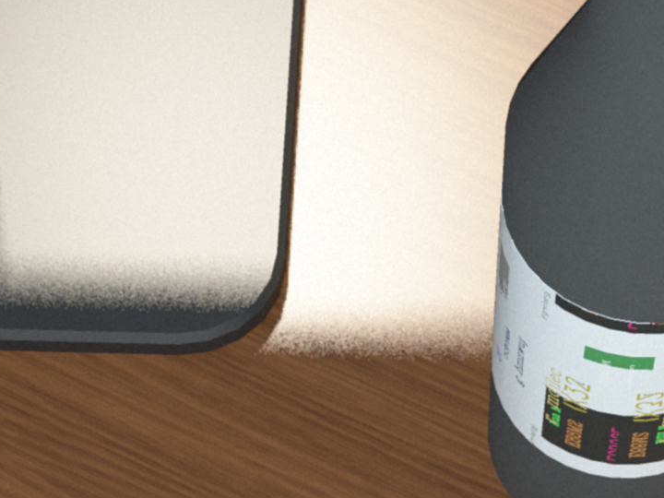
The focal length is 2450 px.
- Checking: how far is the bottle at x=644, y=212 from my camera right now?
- I'd say 0.465 m.
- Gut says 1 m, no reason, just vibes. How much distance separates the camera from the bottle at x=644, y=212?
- It's roughly 0.465 m from the lens.
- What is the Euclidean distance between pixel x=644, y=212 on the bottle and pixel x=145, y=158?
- 0.206 m
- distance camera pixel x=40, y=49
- It's 0.658 m away.
